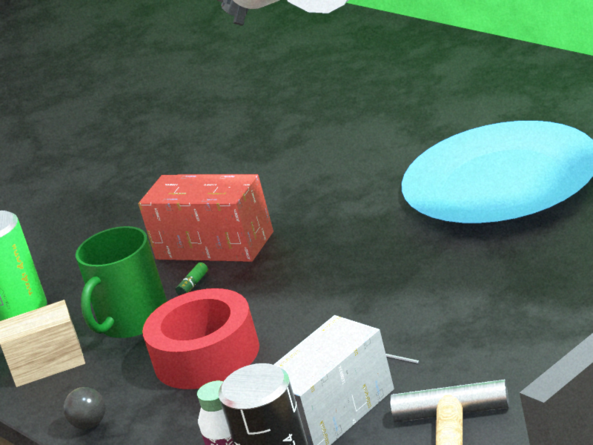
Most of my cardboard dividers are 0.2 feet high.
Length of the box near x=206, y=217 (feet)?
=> 0.5
